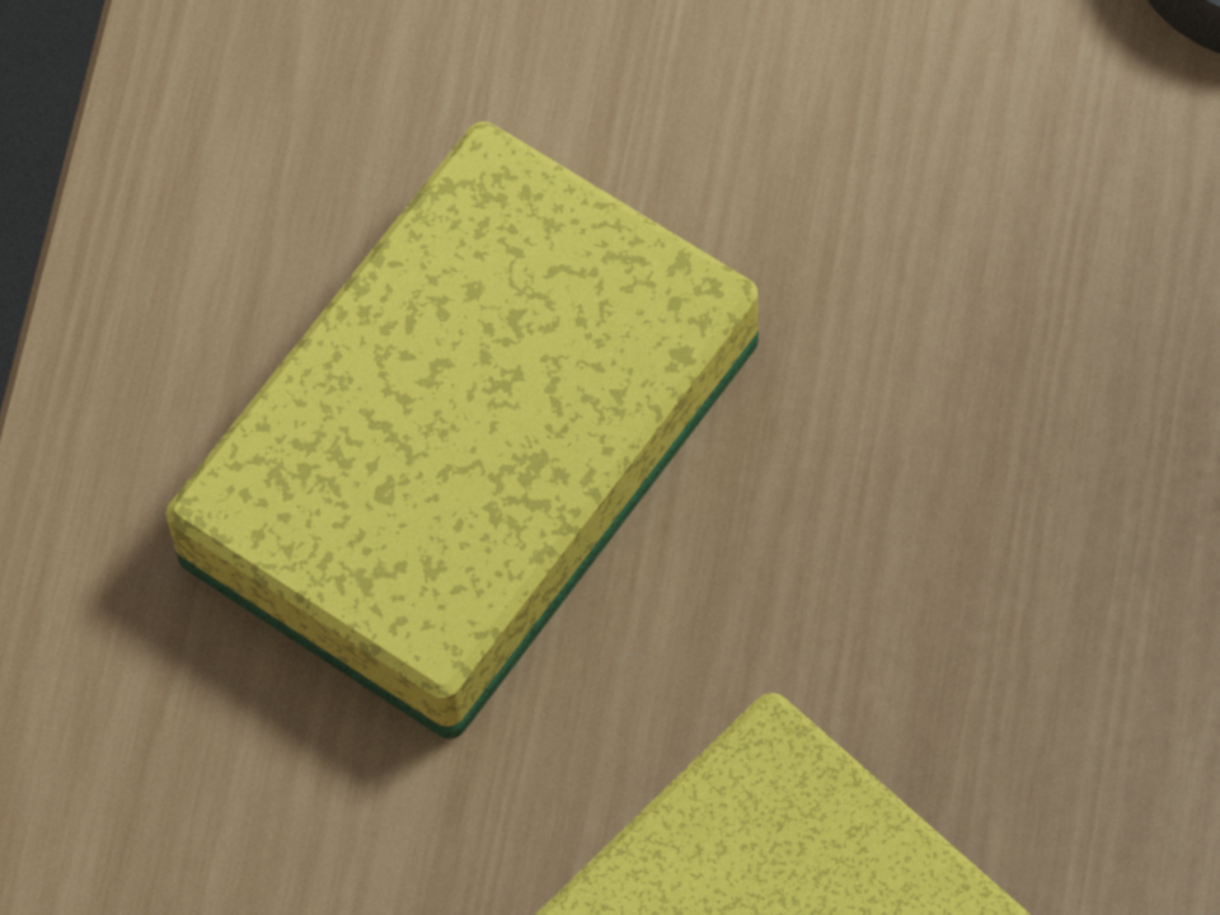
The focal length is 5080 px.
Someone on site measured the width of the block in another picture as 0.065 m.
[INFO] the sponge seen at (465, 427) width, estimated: 0.074 m
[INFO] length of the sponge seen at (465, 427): 0.112 m
